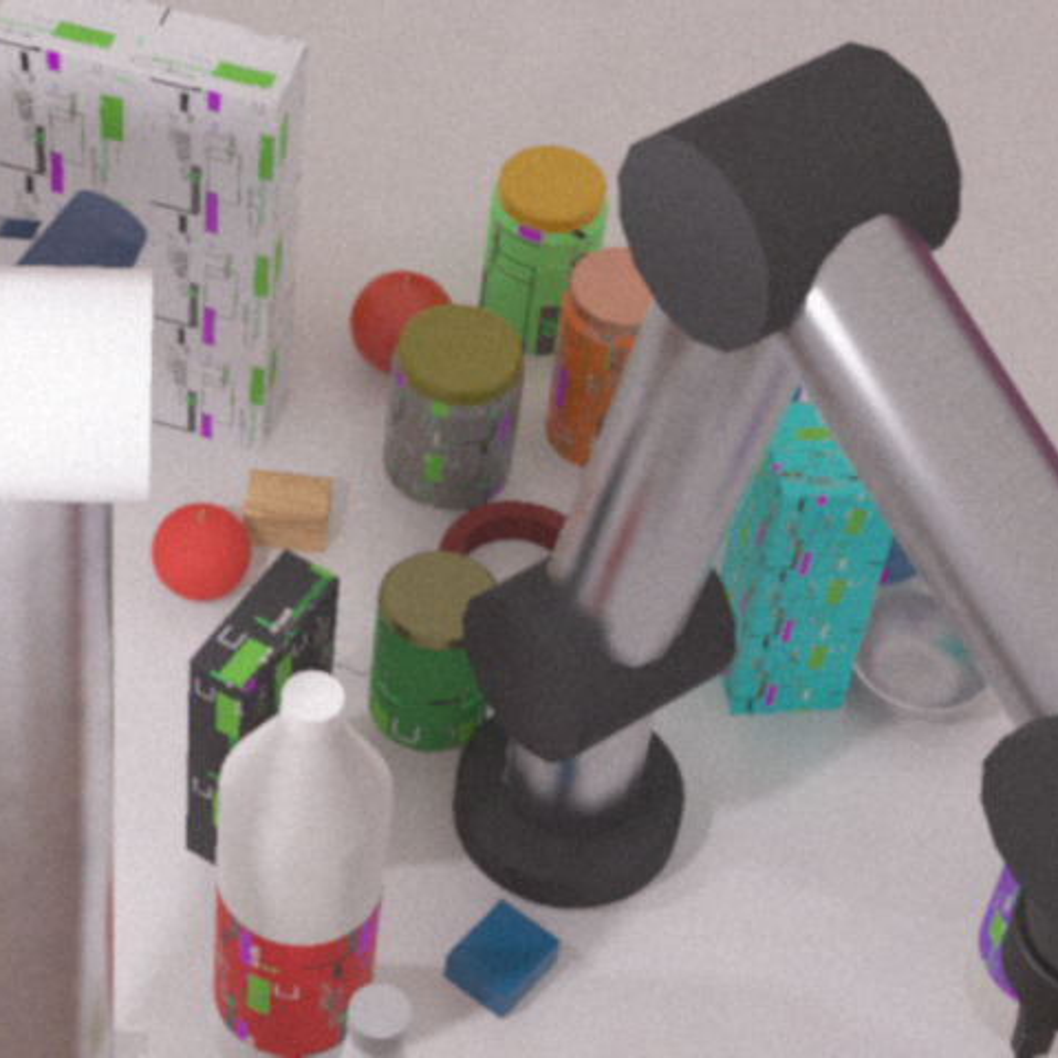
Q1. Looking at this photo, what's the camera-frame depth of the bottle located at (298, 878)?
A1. ~1.52 meters.

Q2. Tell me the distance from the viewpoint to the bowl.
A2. ~1.91 meters.

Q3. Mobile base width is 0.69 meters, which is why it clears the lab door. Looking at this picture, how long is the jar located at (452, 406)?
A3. ~0.13 meters.

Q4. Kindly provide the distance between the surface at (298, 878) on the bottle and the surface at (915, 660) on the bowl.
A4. ~0.55 meters.

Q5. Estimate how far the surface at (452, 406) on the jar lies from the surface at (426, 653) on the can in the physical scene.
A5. ~0.2 meters.

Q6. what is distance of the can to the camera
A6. ~1.77 meters.

